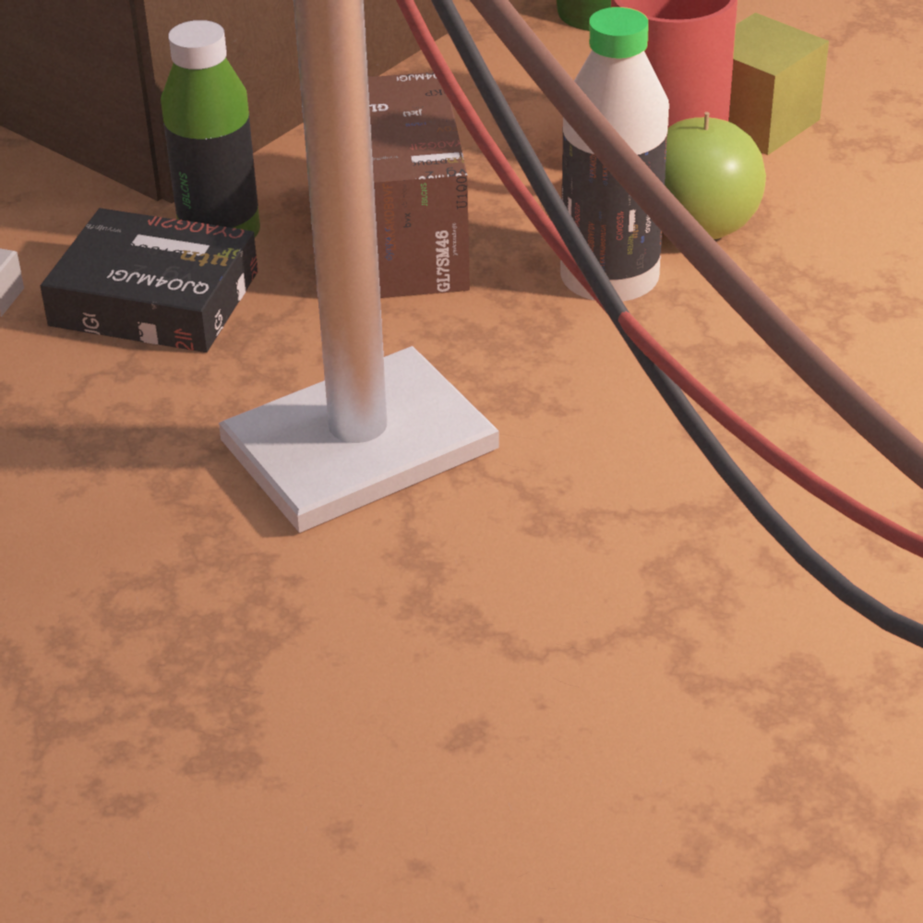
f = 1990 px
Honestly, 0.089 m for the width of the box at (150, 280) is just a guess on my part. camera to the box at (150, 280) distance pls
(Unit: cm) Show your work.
Real size ≈ 10.4 cm
Endpoints: (55, 265), (244, 294)
Size in the image = √((244 − 55)² + (294 − 265)²) = 191 px
Distance from the camera = focal length × real size ÷ size in the image = 1990 × 10.4 ÷ 191 = 108.4 cm
